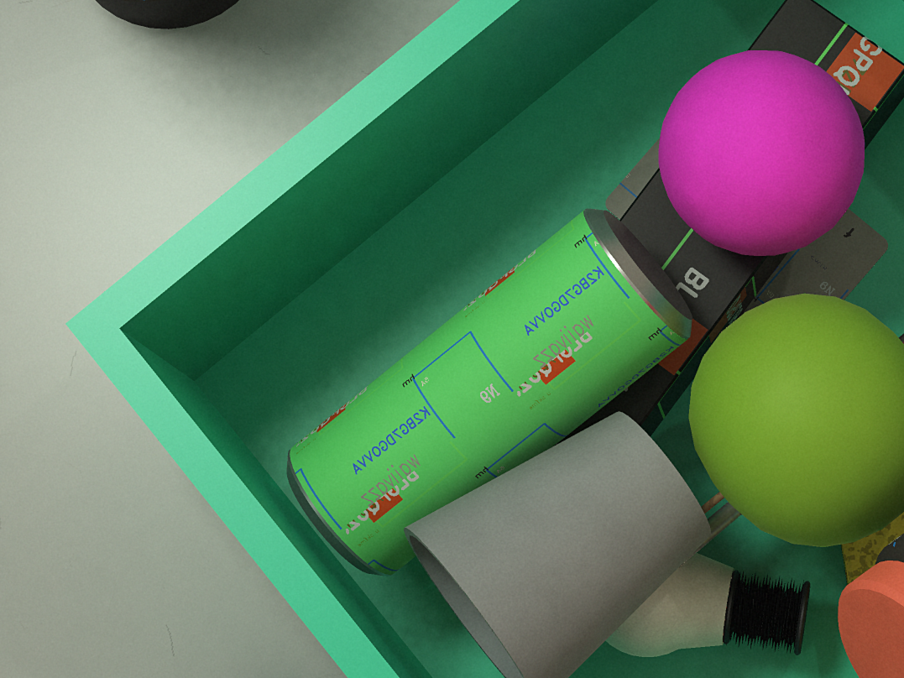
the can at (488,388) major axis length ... 13.8 cm
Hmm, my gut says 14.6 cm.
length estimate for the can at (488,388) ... 13.8 cm
